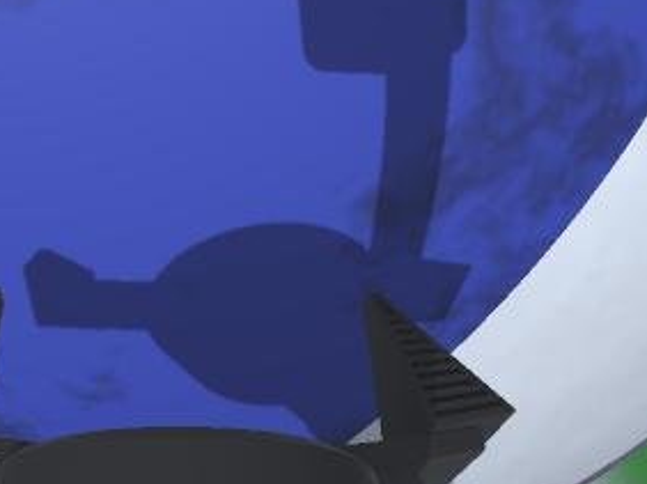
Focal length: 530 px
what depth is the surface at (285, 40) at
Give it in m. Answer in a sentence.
The depth of the surface at (285, 40) is 0.111 m.
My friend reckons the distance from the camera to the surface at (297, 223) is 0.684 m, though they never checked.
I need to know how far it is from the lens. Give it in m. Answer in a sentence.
Seen from the camera, the surface at (297, 223) lies at a depth of 0.147 m.
